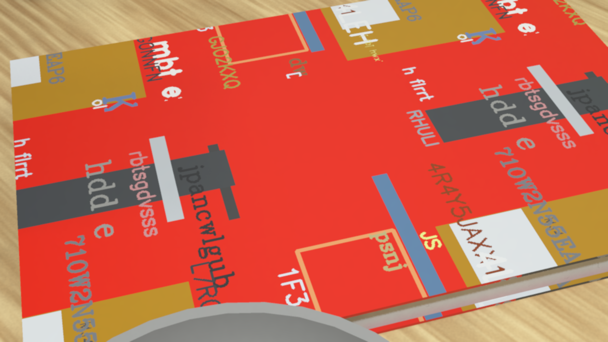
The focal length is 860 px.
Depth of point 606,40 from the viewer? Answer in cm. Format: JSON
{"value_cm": 32.6}
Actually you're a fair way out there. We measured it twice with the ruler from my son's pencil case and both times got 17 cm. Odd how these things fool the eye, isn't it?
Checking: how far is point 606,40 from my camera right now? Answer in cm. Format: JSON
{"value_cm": 17}
